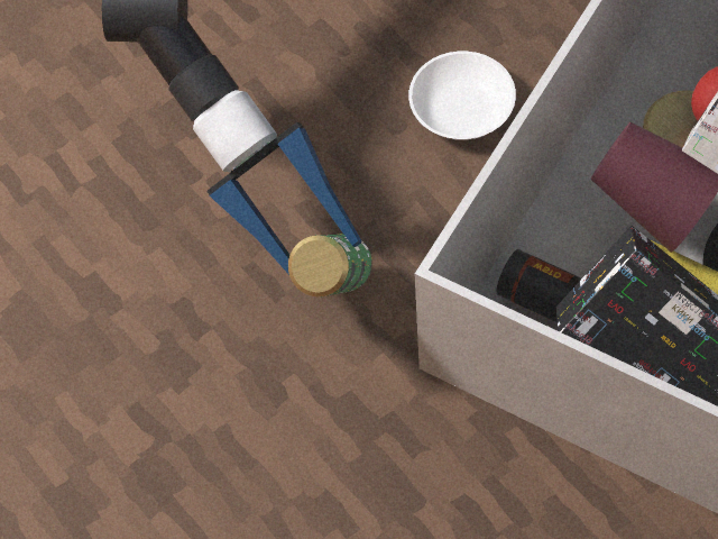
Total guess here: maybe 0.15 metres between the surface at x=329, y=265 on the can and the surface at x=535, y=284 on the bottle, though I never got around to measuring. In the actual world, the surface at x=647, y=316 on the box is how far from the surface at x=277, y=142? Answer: I get 0.37 metres.
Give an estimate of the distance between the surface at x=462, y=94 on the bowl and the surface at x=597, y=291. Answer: Straight line: 0.36 metres.
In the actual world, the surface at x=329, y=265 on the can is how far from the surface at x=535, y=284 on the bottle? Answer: That's roughly 0.21 metres.
